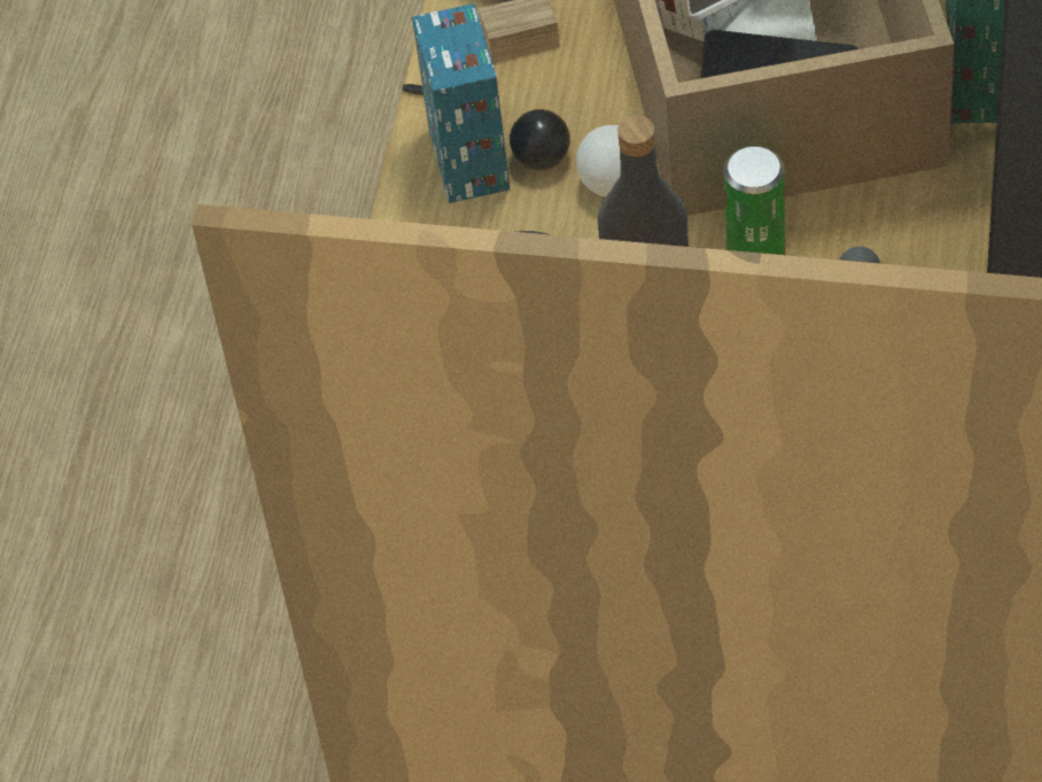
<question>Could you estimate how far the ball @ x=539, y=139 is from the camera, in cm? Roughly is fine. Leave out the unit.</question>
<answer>297</answer>
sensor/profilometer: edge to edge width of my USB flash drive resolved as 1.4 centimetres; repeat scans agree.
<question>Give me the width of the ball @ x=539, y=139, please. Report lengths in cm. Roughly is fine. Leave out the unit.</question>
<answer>5</answer>
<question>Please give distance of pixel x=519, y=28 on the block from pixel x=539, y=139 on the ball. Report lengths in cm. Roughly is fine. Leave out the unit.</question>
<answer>15</answer>
